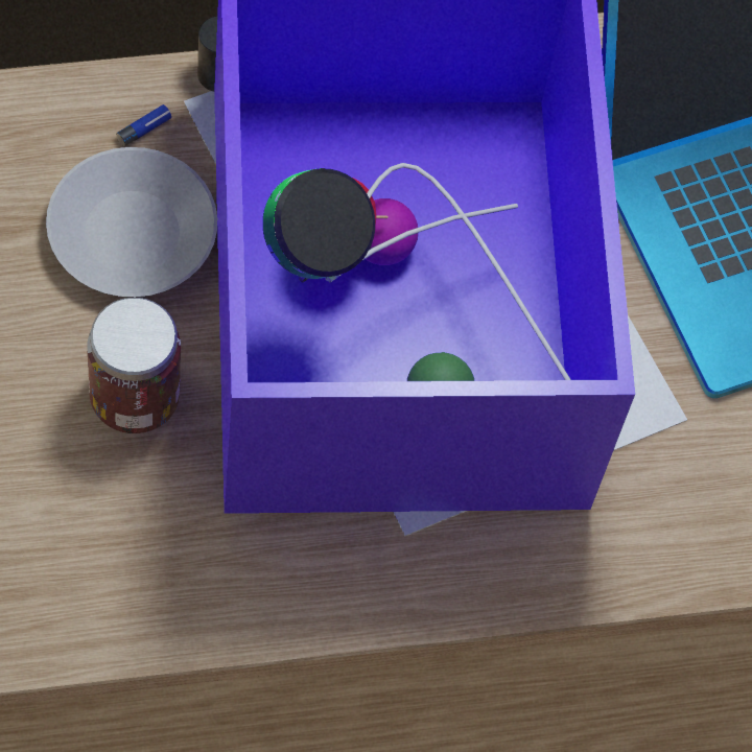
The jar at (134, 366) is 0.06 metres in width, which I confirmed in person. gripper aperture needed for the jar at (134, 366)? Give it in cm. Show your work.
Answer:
Real span: about 6.0 cm (from the question)
So the width is 6.0 cm.
